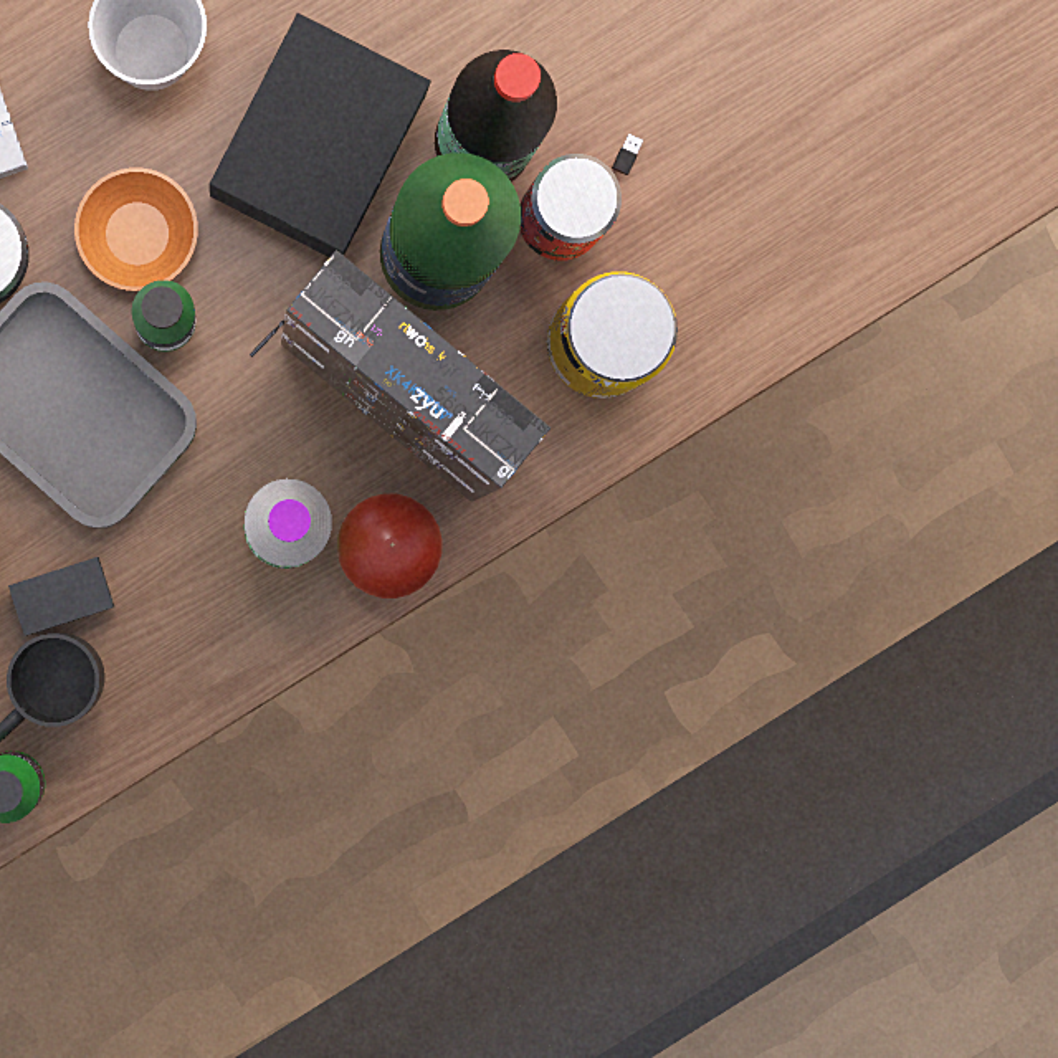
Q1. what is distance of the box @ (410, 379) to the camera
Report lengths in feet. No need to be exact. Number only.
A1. 7

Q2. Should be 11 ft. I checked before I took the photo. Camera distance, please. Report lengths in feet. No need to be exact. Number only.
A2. 11

